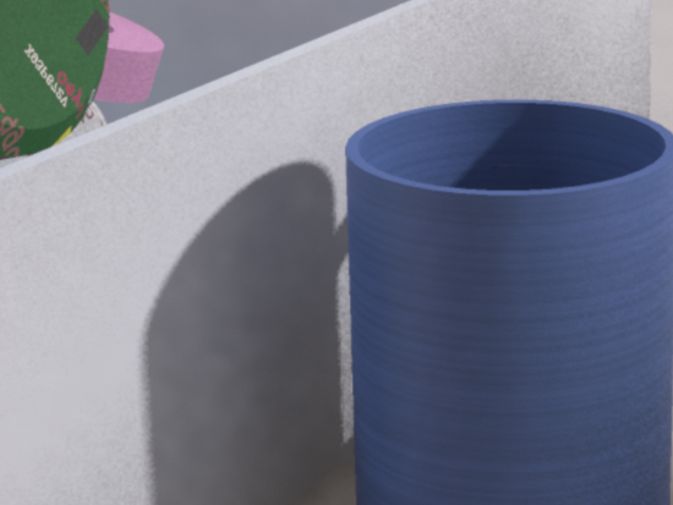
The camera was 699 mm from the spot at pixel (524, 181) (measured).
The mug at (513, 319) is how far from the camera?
611 mm from the camera.
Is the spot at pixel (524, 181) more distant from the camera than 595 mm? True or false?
True.
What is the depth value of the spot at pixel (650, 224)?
Depth: 619 mm.
